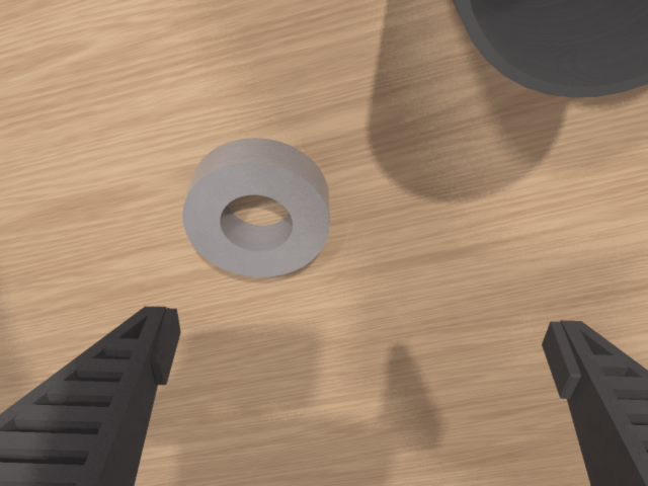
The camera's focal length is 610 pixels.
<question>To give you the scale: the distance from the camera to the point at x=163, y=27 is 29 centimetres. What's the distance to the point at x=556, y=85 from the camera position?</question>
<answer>Depth: 19.1 centimetres.</answer>
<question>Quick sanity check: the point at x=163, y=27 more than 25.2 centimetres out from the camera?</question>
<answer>yes</answer>
